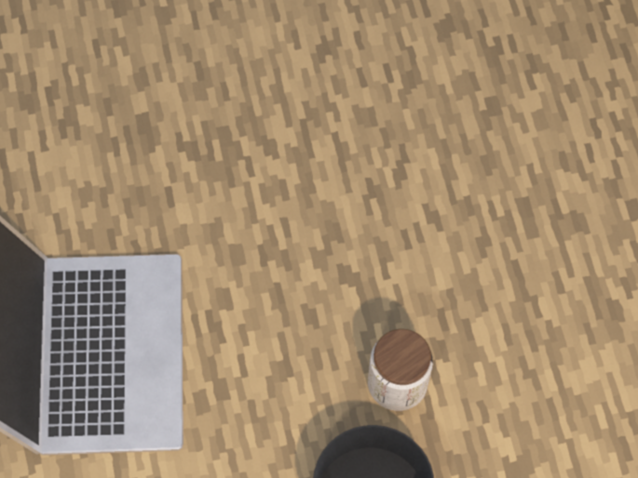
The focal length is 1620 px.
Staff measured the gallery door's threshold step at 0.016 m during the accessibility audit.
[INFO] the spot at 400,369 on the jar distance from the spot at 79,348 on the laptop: 0.5 m
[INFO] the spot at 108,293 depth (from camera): 2.5 m
